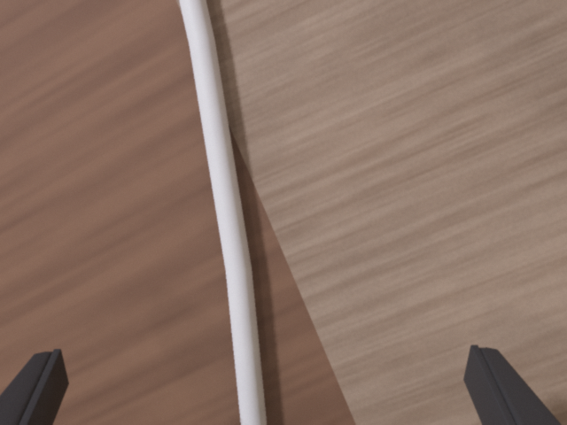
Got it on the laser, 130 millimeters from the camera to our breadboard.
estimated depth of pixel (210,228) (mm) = 154
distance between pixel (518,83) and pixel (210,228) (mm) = 86
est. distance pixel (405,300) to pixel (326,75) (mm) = 61
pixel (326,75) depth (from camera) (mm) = 148
